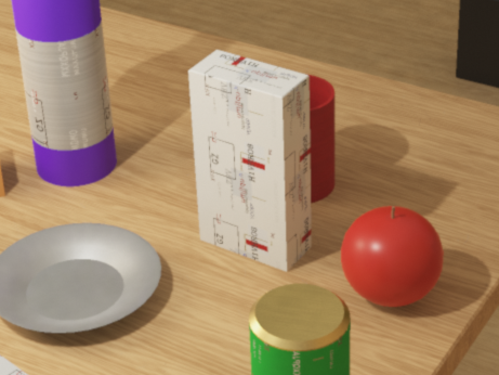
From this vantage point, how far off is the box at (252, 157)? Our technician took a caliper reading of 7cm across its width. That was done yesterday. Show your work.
Actual size ≈ 7.0 cm (your figure)
Edges: (195, 161), (310, 160)
Apparent size = √((310 - 195)² + (161 - 160)²) = 115 px
Focal length ≈ 1300 px
Distance = focal length × actual size / apparent size = 1300 × 7.0 / 115 = 79.1 cm
